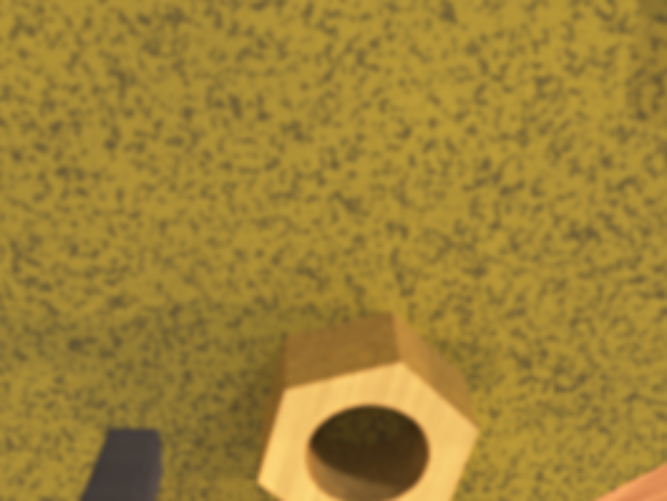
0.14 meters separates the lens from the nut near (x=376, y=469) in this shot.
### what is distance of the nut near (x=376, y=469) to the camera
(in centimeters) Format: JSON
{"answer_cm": 14}

